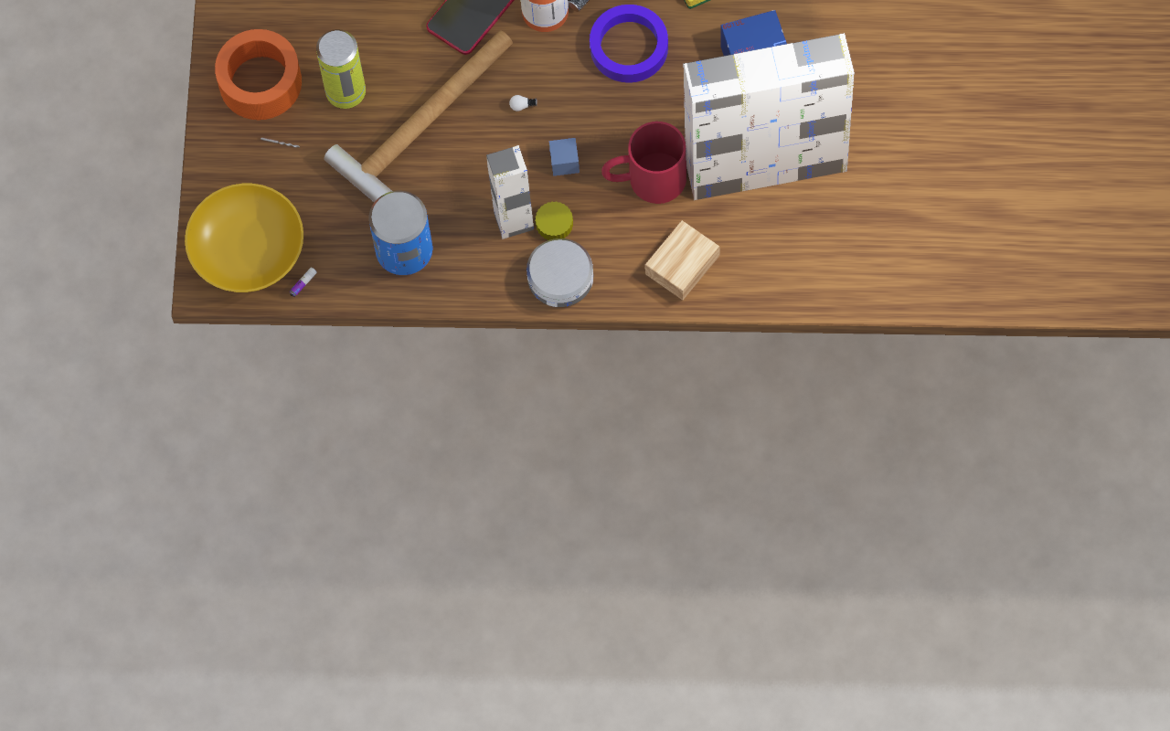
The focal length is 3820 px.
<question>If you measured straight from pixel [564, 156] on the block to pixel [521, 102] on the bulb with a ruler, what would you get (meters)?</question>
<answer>roughly 0.1 m</answer>
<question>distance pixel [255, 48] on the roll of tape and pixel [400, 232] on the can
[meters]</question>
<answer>roughly 0.38 m</answer>
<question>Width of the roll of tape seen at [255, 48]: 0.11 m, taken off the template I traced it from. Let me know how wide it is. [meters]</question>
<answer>0.11 m</answer>
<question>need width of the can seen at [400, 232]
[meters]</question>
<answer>roughly 0.07 m</answer>
